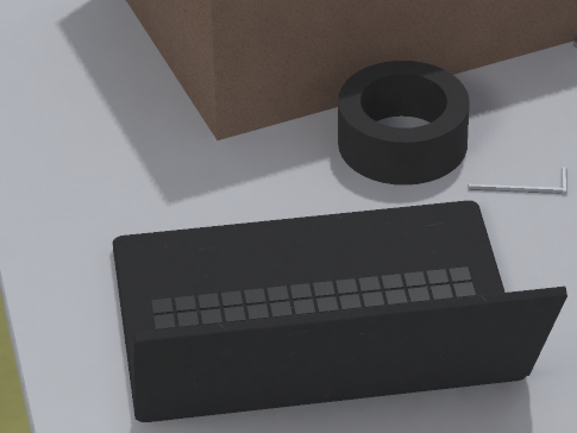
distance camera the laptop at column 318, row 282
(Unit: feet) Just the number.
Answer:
6.7
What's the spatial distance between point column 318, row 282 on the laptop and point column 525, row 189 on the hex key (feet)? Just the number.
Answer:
0.7
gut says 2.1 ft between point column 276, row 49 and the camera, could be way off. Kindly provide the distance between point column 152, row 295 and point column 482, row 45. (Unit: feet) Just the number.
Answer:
1.4
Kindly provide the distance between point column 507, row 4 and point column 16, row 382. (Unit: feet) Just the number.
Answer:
3.6
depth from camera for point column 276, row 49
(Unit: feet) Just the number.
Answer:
7.1
